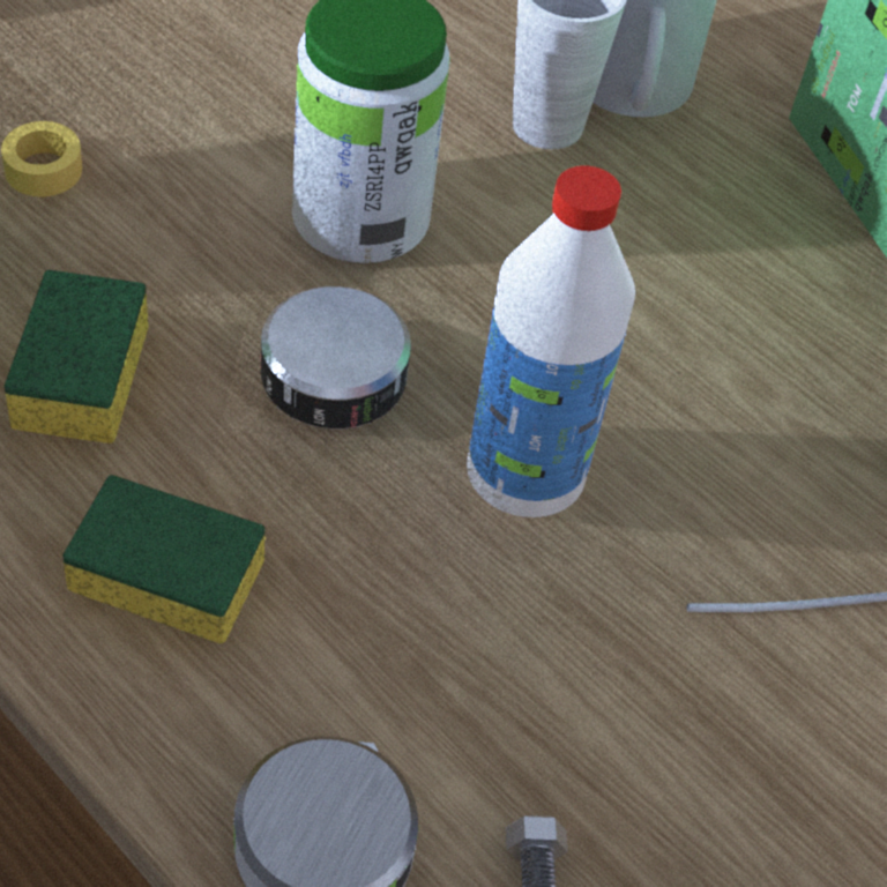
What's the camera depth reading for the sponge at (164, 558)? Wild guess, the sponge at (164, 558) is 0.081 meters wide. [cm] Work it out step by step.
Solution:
Physical size ≈ 6.4 cm
Edge pixels: (142, 616), (183, 499)
Size in pixels = √((183 - 142)² + (616 - 499)²) = 124 px
Focal length ≈ 1700 px
Distance from the camera = focal length × physical size / size in pixels = 1700 × 6.4 / 124 = 87.7 cm
